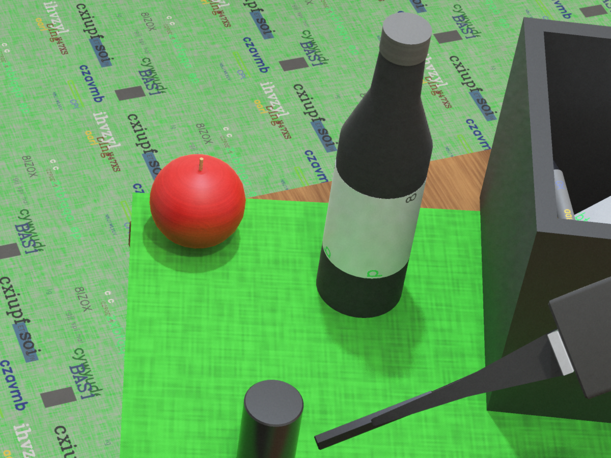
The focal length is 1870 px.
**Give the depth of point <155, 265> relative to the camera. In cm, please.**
Roughly 128.2 cm

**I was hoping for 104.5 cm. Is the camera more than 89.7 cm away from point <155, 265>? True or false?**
True

